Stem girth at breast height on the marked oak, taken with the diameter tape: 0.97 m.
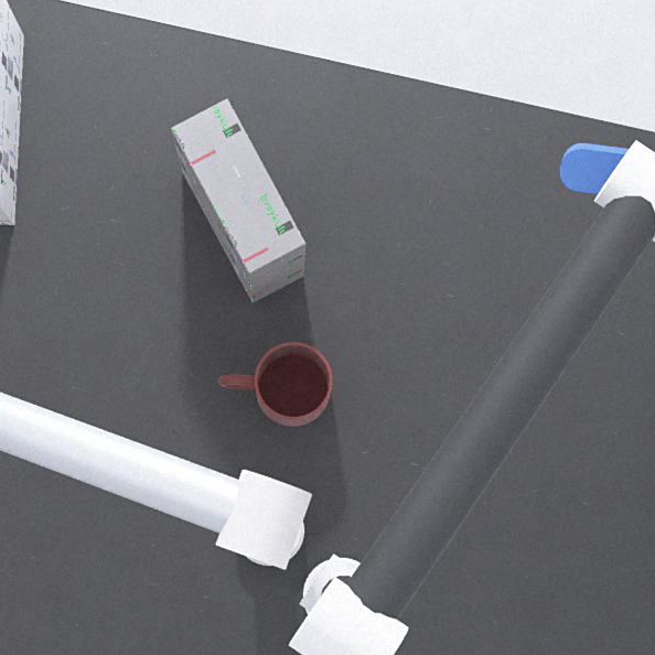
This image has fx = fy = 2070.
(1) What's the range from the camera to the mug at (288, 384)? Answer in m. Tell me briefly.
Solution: Around 2.12 m.
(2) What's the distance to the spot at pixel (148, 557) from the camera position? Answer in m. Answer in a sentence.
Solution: It's about 2.11 m away.
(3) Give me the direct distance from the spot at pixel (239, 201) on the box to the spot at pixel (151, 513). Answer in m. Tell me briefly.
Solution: Approximately 0.37 m.
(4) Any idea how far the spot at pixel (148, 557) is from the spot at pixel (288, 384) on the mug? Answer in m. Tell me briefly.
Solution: Close to 0.23 m.
